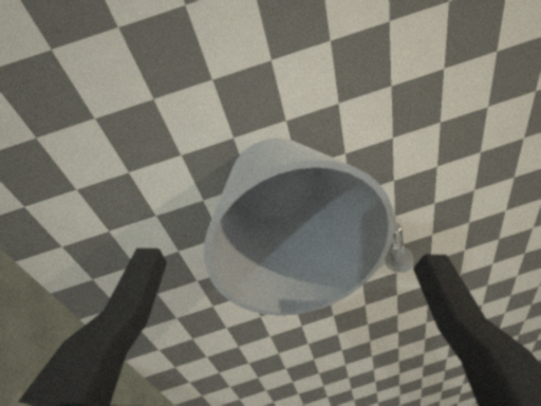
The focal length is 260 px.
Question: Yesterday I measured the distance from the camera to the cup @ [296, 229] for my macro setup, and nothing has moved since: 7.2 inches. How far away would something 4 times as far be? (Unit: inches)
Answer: 28.8

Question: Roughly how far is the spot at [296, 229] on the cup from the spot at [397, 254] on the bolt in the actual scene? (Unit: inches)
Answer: 3.8

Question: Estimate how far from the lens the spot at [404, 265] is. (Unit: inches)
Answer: 8.5

